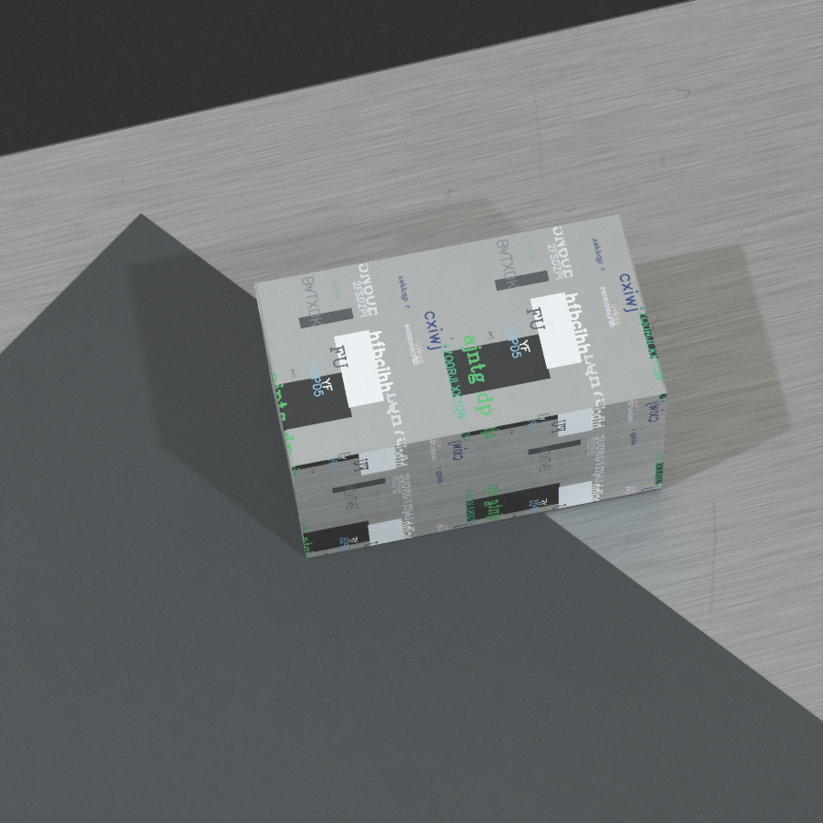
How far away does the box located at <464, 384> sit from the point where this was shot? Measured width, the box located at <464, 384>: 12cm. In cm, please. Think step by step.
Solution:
Actual size = 12.0 cm (from the question)
Endpoints: (279, 420), (654, 346)
Size in pixels = sqrt((654 - 279)^2 + (420 - 346)^2) = 382 px
Focal length: about 3430 px
Distance from the camera = focal length * actual size / size in pixels = 3430 * 12.0 / 382 = 107.7 cm
